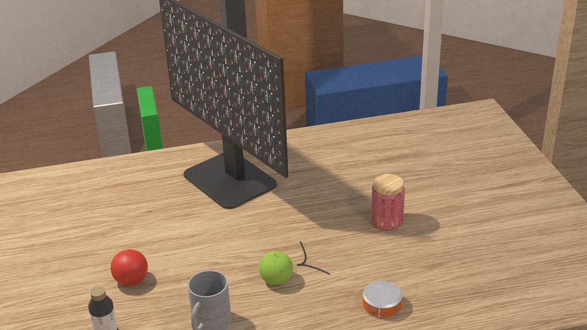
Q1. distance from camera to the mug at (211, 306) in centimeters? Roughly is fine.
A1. 174 centimetres.

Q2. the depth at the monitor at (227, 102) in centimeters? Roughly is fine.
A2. 209 centimetres.

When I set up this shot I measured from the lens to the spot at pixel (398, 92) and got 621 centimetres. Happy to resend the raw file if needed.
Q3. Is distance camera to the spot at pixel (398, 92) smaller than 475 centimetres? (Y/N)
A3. N.

